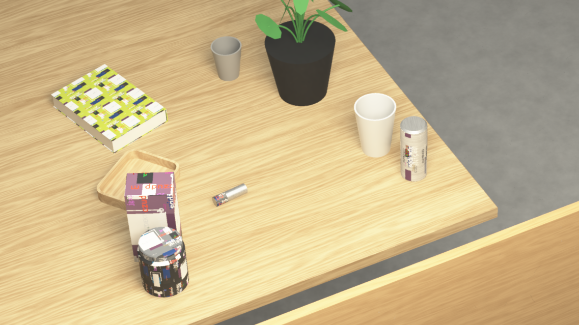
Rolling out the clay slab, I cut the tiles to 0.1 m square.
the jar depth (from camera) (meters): 3.3
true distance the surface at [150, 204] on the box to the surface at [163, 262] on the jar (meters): 0.1
